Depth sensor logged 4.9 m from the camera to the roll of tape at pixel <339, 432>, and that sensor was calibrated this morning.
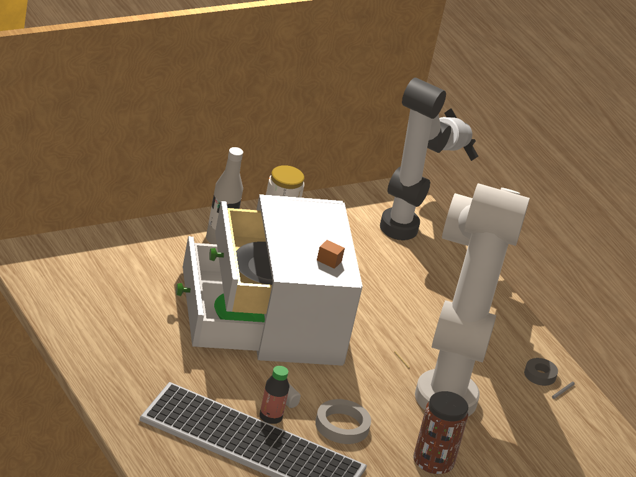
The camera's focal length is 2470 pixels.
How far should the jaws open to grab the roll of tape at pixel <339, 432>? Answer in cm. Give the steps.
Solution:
Depth ~ 490.0 cm, as given
Endpoints: (316, 414), (369, 428)
Apparent span = sqrt((369 - 316)**2 + (428 - 414)**2) = 55 px
Physical span = depth * apparent span / focal length = 490.0 * 55 / 2470 = 10.9 cm
